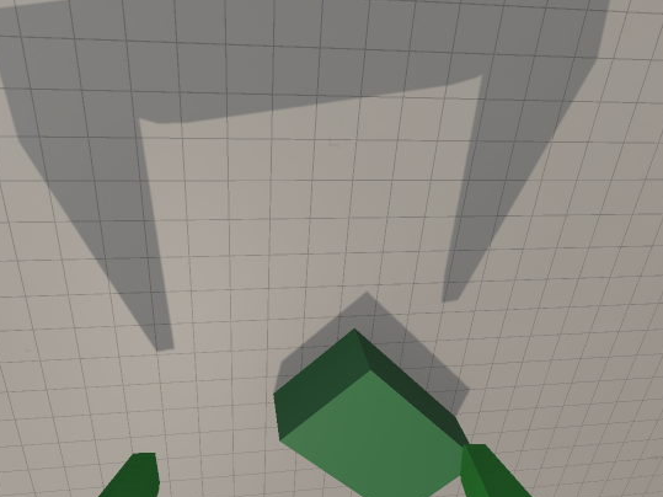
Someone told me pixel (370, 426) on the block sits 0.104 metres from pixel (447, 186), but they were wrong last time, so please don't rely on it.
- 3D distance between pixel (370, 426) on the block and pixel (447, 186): 0.075 metres.
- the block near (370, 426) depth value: 0.162 metres.
